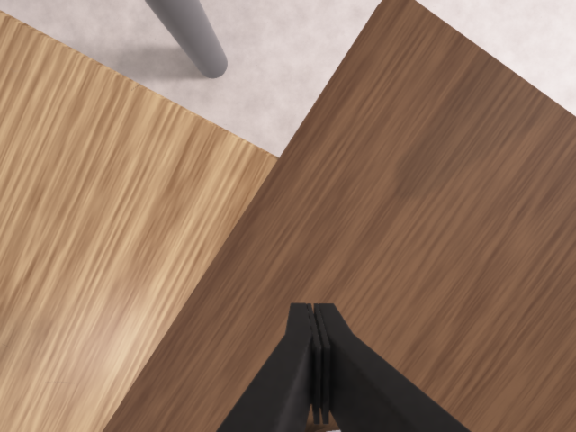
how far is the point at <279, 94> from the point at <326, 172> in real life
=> Roughly 84.8 centimeters in a straight line.
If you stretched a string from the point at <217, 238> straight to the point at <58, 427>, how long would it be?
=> My estimate is 17.1 centimeters.
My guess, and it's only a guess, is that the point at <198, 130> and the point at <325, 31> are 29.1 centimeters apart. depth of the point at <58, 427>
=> The point at <58, 427> sits about 22.1 centimeters away.
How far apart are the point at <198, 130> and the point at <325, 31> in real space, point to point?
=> approx 92.2 centimeters
